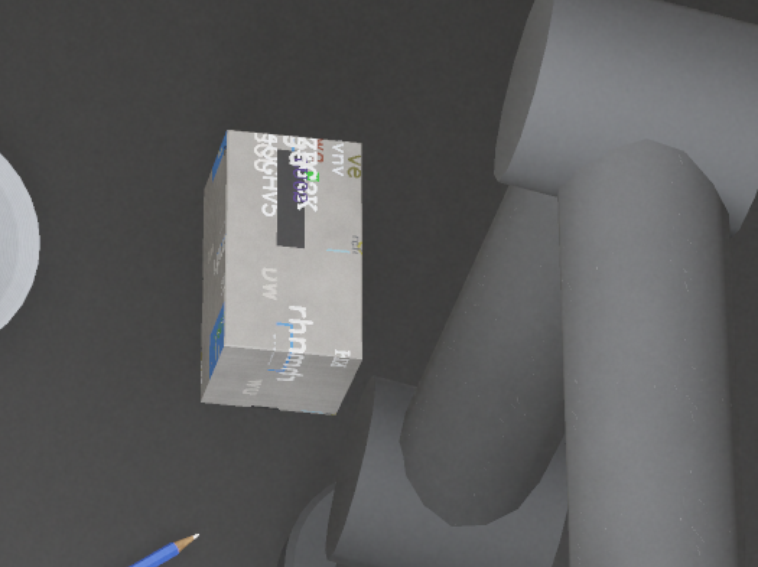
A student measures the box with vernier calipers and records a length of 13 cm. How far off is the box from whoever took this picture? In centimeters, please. Depth: 202 cm.
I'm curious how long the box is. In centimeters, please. 13 cm.
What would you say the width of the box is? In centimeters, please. 8 cm wide.
